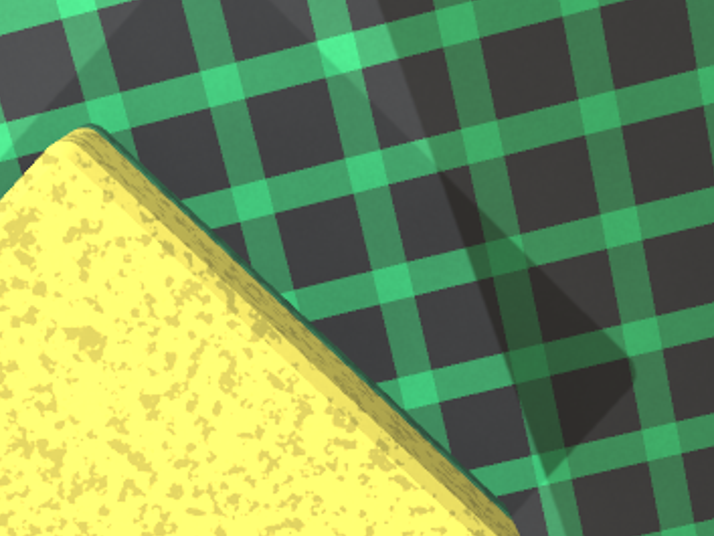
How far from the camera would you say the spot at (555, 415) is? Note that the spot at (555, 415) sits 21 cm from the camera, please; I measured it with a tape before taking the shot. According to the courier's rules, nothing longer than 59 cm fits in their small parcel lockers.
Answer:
21 cm
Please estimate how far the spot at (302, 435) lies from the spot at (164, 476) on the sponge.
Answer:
About 2.1 cm
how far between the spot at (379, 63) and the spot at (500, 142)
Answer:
About 2.2 cm
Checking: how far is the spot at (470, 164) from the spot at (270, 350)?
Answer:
About 4.7 cm
